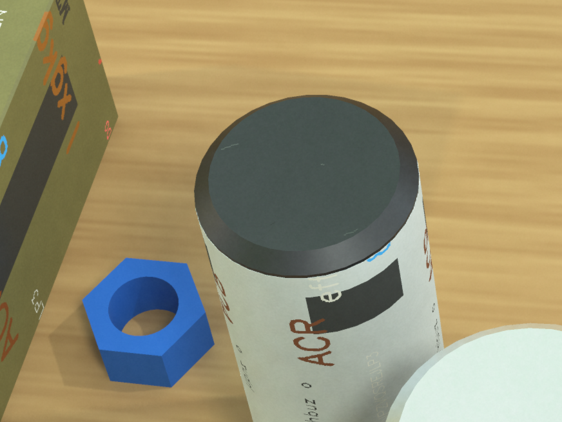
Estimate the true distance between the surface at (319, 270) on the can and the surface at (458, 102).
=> 20.2 cm
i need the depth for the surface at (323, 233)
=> 53.6 cm
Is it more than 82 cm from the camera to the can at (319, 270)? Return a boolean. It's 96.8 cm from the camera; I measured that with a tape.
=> true
